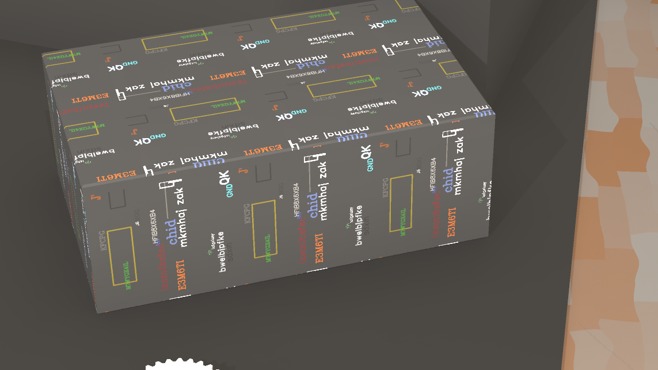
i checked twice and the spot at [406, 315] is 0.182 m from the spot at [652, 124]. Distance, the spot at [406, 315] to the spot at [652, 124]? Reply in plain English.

The vector from the spot at [406, 315] to the spot at [652, 124] has a length of 0.182 m.

